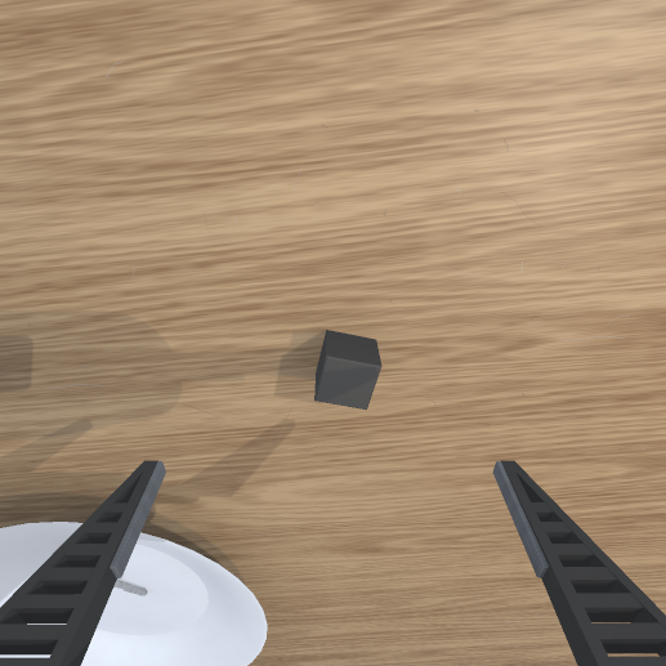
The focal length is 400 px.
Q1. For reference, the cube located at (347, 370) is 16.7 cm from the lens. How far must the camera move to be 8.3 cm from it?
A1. 8.4 cm.

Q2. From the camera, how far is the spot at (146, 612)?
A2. ~29.5 cm.

